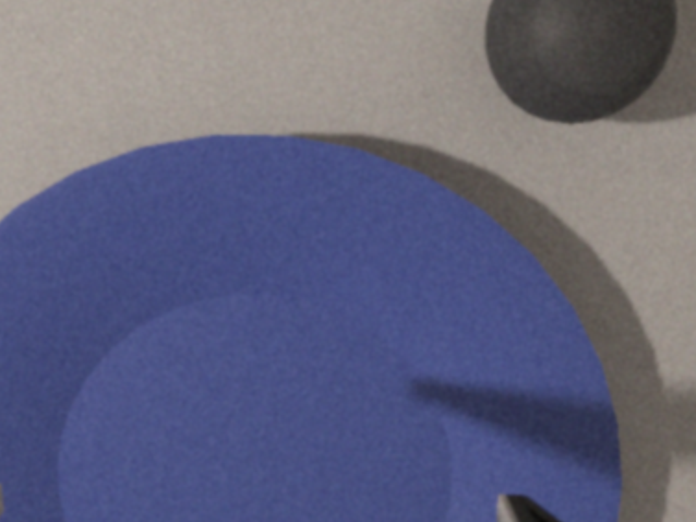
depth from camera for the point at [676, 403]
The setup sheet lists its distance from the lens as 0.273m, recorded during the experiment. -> 0.273m
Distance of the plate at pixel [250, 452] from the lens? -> 0.263m
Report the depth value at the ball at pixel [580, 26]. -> 0.2m
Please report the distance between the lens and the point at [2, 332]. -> 0.239m
